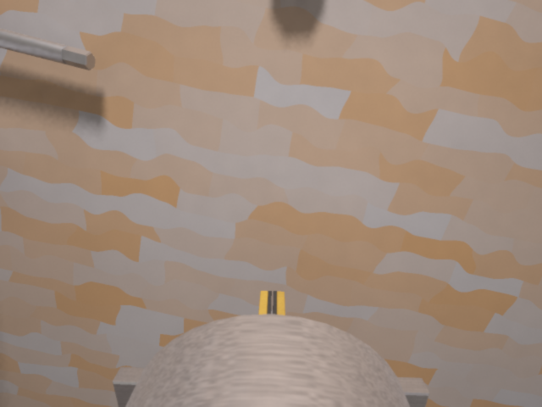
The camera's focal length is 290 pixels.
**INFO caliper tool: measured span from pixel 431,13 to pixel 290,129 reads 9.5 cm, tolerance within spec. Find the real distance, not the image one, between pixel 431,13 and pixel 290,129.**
The stated value is 9.5 cm.

